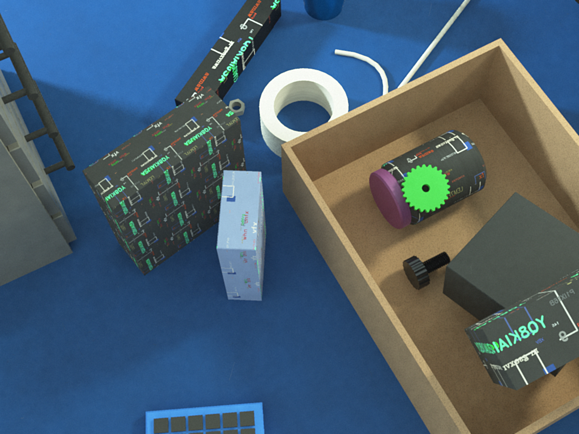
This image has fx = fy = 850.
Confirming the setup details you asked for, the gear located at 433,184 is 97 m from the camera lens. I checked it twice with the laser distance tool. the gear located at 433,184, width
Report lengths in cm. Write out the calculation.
97 m can't be right, so I'll go by the picture.
Distance from the camera: about 96.8 cm
Endpoints: (409, 202), (441, 174)
Size in pixels = sqrt((441 - 409)^2 + (202 - 174)^2) = 43 px
Physical size = distance from the camera * size in pixels / focal length = 96.8 * 43 / 850 = 4.9 cm
